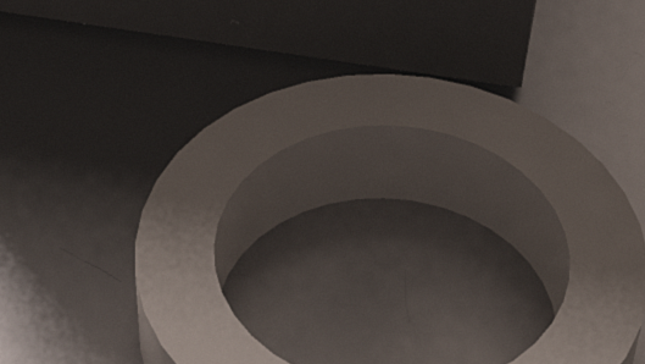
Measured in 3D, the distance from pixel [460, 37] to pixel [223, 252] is 87 mm.
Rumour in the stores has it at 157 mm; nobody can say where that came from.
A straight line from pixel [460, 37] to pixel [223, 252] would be 87 mm long.
